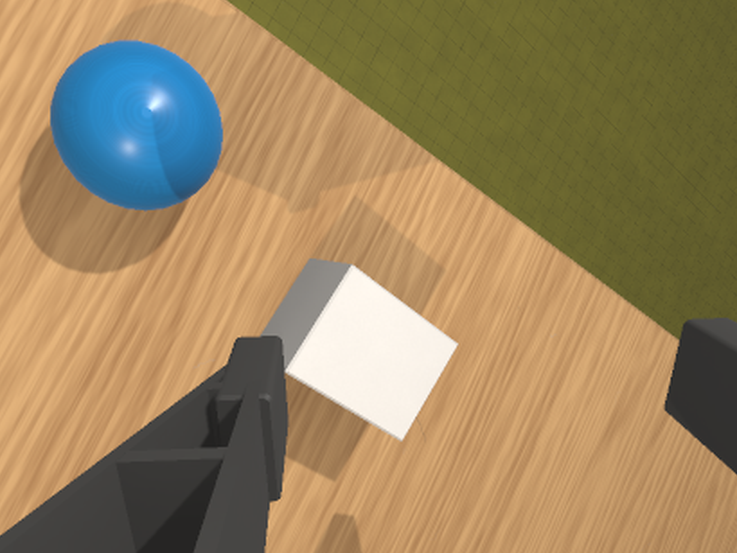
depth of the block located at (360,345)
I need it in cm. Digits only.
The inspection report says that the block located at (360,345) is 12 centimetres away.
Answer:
12
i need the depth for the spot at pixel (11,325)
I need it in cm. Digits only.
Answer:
10.9
